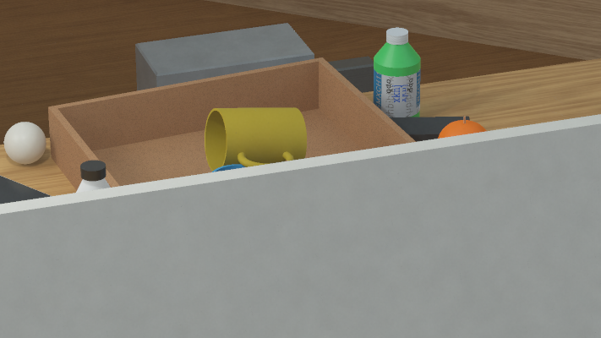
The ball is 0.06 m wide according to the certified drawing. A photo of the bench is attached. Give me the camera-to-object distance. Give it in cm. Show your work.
Real size = 6.0 cm, as given
Edge pixels: (4, 142), (46, 142)
Apparent size = 46 - 4 = 42 px
Focal length ≈ 2340 px
Distance from the camera = focal length · real size / apparent size = 2340 · 6.0 / 42 = 334.3 cm
